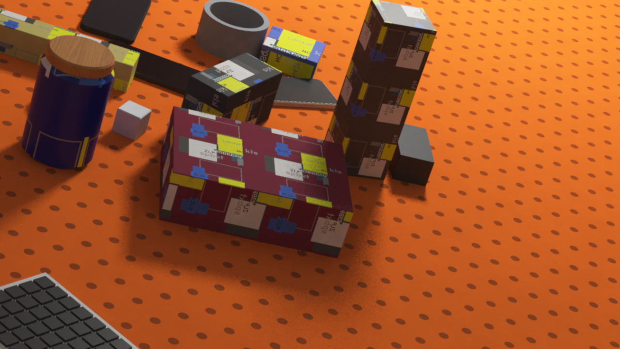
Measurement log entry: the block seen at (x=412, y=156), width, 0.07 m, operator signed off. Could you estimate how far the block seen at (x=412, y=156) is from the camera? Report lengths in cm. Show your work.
Physical size: about 7.0 cm (given)
Opposite edges: (395, 148), (434, 162)
Size in the image = sqrt((434 - 395)^2 + (162 - 148)^2) = 41 px
Focal length: about 1770 px
Depth = focal length * physical size / size in the image = 1770 * 7.0 / 41 = 302.2 cm
